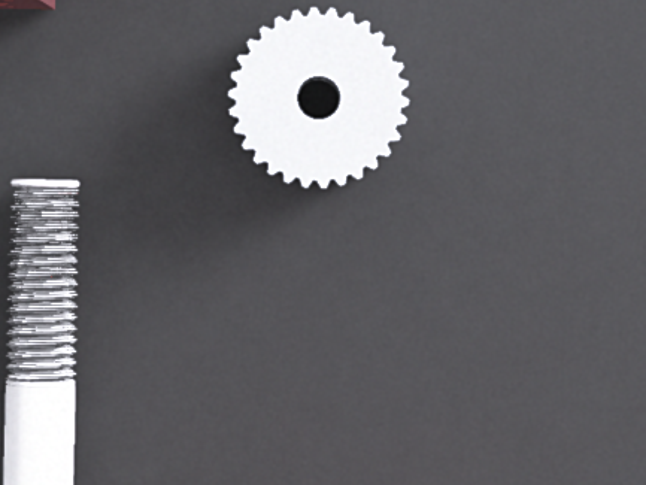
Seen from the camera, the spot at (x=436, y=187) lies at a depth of 0.415 m.
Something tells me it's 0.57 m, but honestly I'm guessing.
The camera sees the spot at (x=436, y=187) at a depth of 0.415 m.
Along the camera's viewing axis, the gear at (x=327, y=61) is 0.394 m out.
